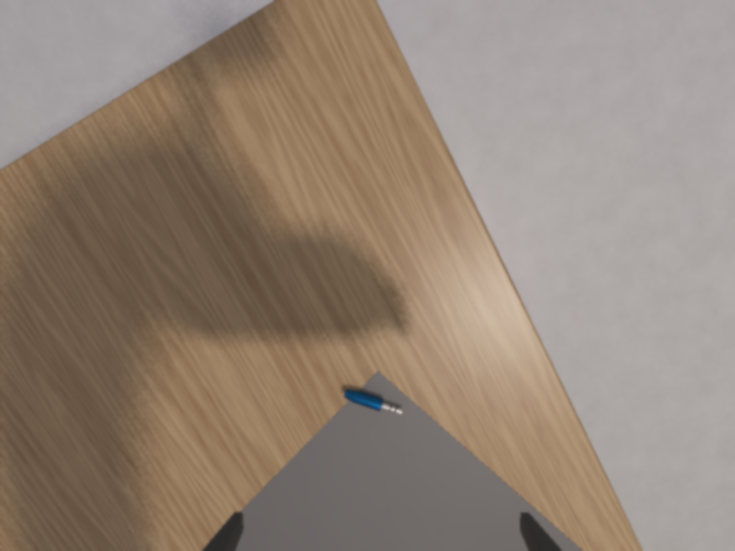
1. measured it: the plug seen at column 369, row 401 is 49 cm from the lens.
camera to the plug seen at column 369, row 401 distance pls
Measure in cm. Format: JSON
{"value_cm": 49}
